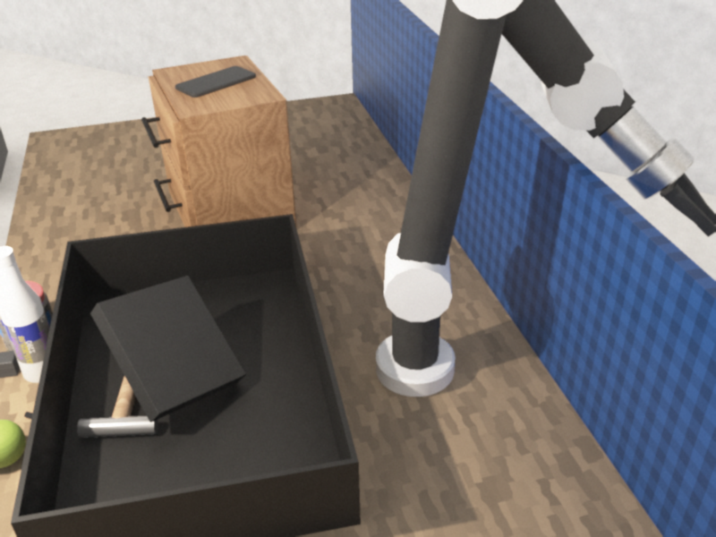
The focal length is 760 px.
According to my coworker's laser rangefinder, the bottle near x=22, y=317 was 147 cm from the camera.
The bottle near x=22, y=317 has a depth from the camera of 147 cm.
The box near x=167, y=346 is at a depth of 145 cm.
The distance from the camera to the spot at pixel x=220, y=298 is 178 cm.
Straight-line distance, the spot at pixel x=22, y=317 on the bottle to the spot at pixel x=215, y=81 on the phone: 76 cm.
